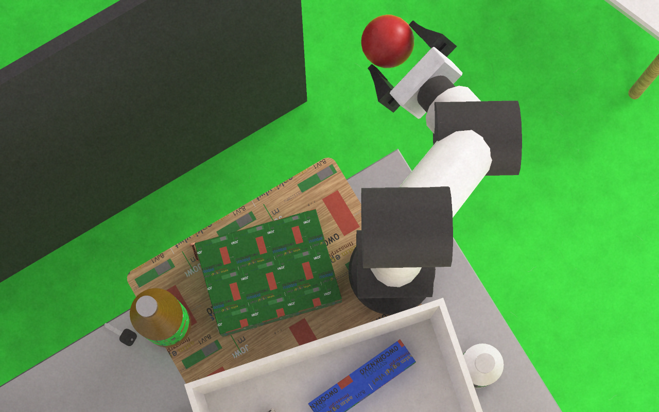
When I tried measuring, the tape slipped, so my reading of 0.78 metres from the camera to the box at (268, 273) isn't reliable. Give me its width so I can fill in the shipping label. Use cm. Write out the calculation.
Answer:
Distance: about 249.5 cm
Edge pixels: (207, 290), (329, 255)
Size in the image = sqrt((329 - 207)^2 + (290 - 255)^2) = 127 px
Focal length: about 1580 px
Real size = distance * size in the image / focal length = 249.5 * 127 / 1580 = 20.1 cm
